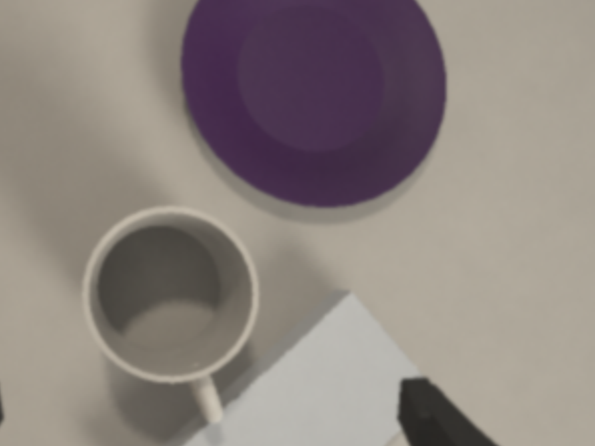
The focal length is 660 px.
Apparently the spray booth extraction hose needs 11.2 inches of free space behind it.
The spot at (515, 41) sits 20.1 inches from the camera.
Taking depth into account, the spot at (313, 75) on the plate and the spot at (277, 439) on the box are 9.8 inches apart.
